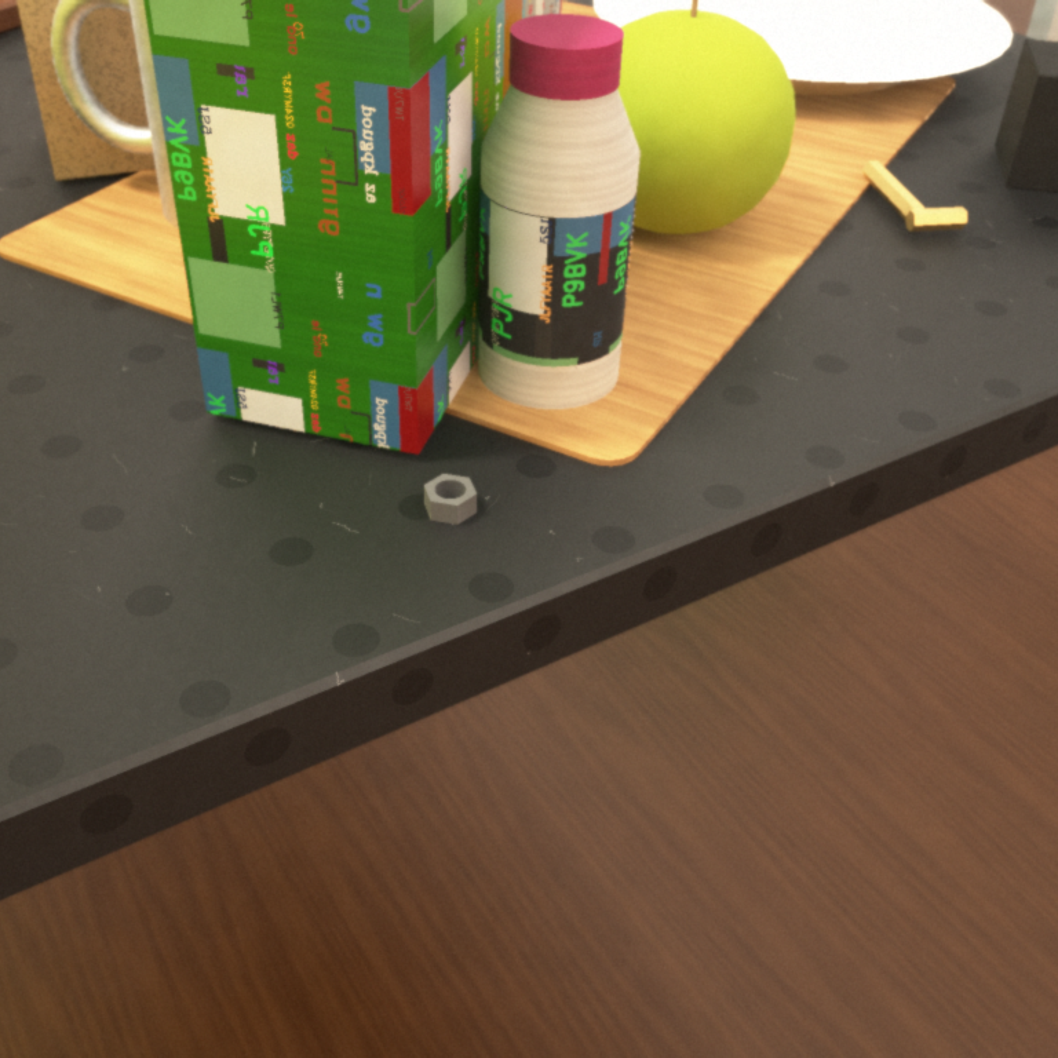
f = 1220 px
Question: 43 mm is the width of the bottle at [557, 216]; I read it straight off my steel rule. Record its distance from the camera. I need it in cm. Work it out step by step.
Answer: True size ≈ 4.3 cm (given)
Endpoints: (480, 209), (634, 213)
Size in the image = √((634 − 480)² + (213 − 209)²) = 154 px
Depth = focal length × true size / size in the image = 1220 × 4.3 / 154 = 34.1 cm
